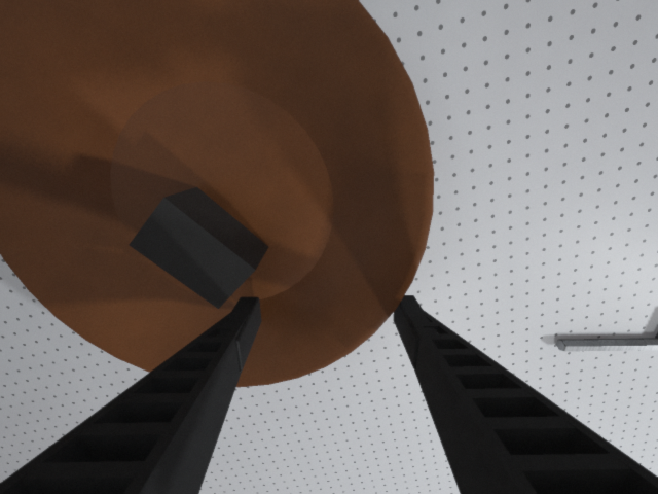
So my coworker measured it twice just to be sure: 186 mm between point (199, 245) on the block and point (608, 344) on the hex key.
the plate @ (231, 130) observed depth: 93 mm.
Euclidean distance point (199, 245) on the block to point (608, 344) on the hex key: 186 mm.
